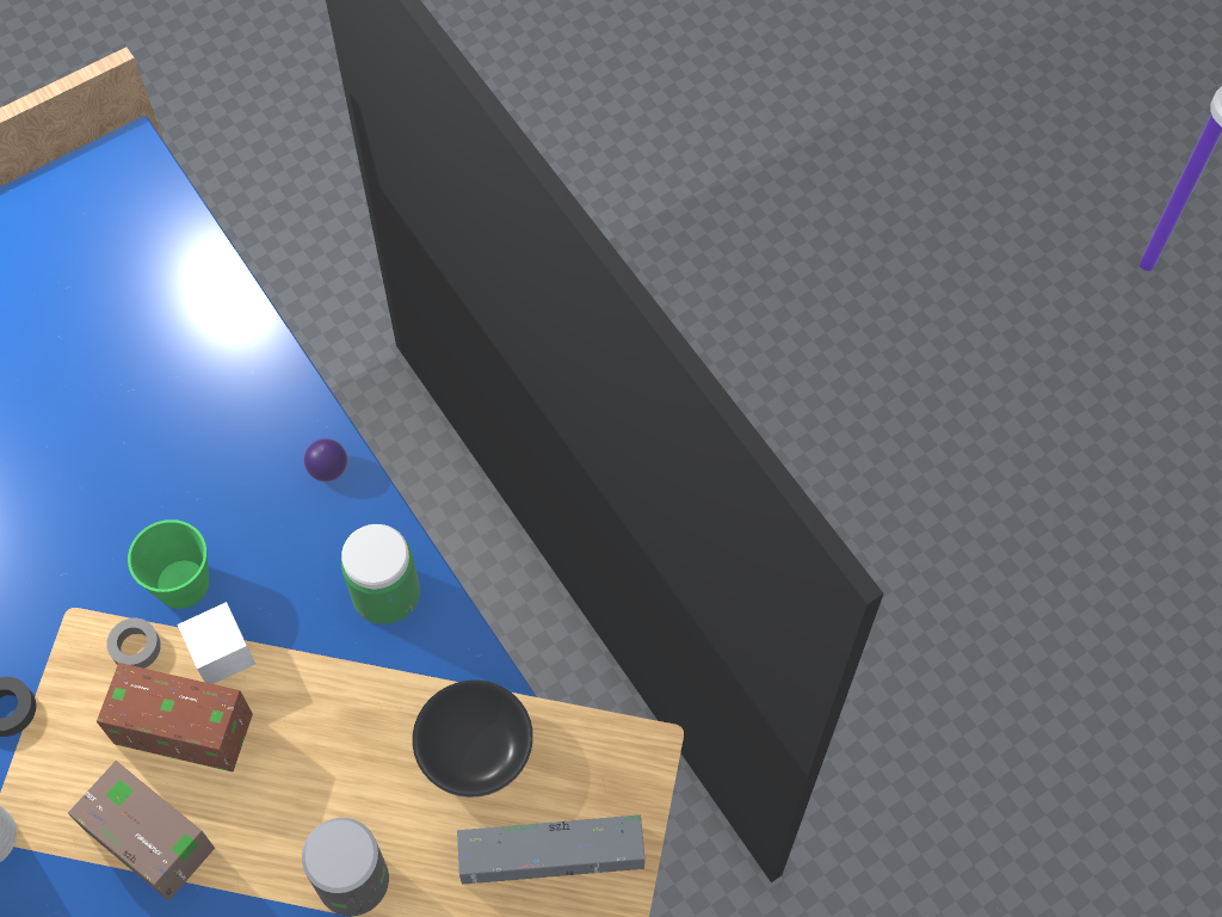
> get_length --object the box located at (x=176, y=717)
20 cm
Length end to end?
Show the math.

Real size: about 20.0 cm (your figure)
No estimate is needed, so the answer is 20.0 cm.
